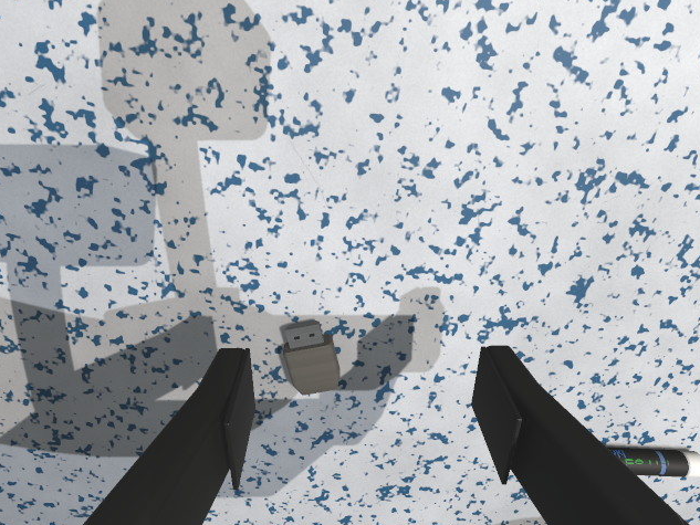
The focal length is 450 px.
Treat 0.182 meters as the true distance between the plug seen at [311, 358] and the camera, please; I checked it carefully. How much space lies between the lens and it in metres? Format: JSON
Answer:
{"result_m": 0.182}
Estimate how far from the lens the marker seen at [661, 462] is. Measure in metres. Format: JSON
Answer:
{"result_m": 0.21}
